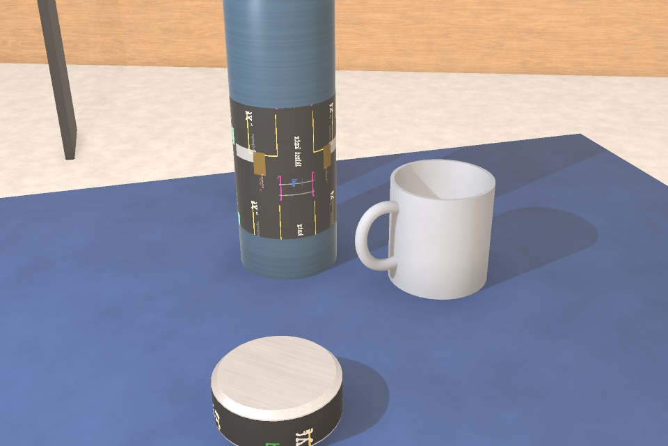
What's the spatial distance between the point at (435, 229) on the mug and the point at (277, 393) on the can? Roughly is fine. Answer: 20cm
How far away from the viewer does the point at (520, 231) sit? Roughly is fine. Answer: 74cm
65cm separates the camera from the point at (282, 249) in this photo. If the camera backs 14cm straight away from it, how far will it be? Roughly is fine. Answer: 79cm
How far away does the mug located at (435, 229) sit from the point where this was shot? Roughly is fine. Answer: 61cm
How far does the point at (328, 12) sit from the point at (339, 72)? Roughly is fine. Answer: 315cm
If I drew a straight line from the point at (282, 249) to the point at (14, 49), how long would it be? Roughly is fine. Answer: 368cm
